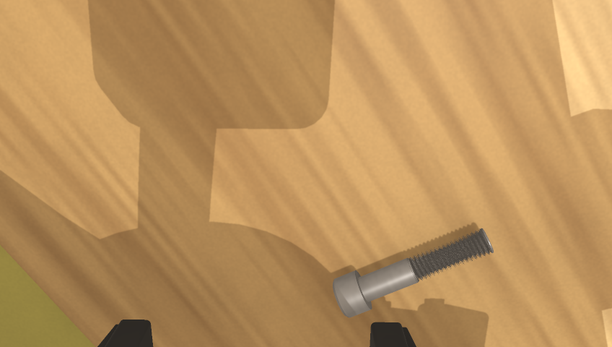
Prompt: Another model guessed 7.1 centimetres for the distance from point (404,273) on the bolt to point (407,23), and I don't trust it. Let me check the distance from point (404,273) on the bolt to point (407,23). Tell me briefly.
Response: About 5.2 centimetres.

